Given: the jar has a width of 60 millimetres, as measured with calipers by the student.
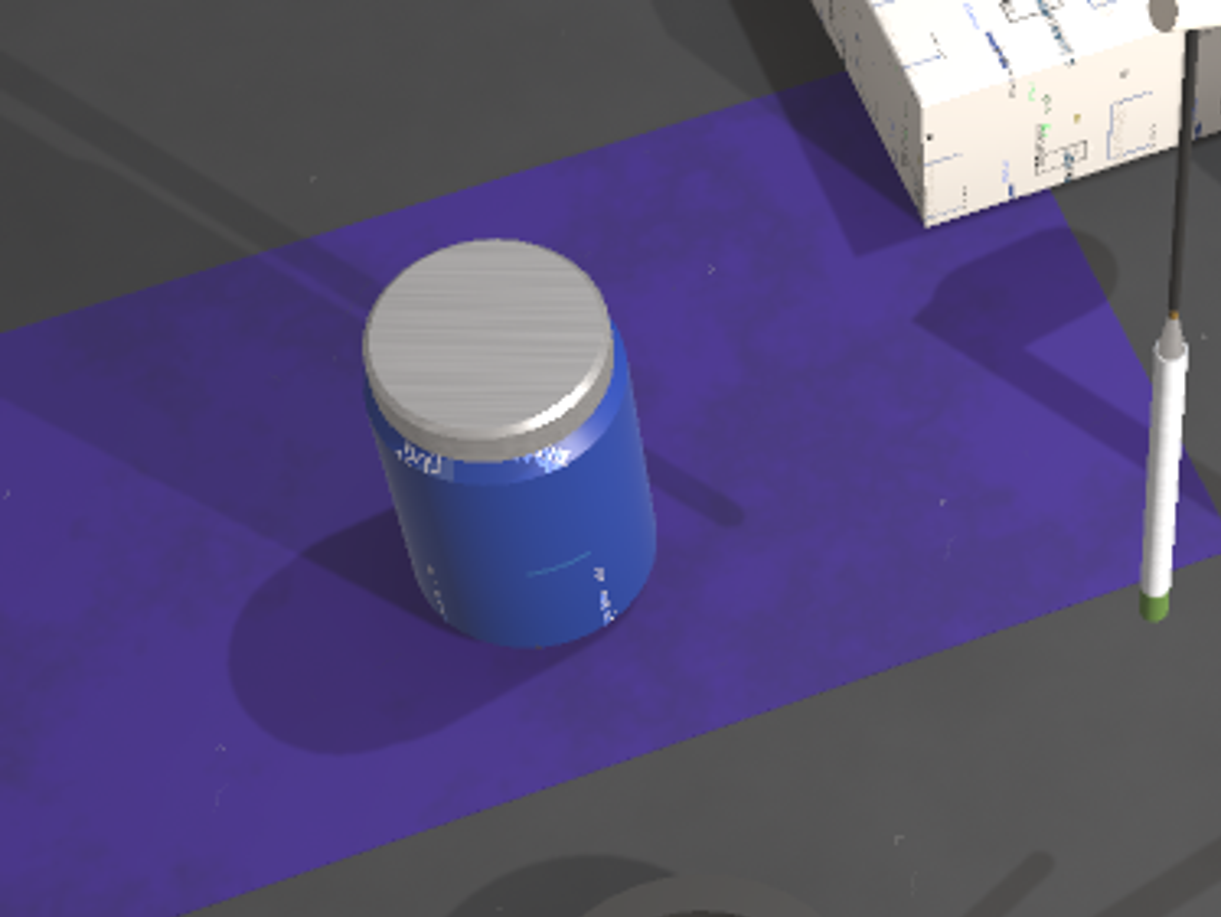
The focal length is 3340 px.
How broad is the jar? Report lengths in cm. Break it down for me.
Actual size ≈ 6.0 cm (given)
No estimate is needed, so the answer is 6.0 cm.
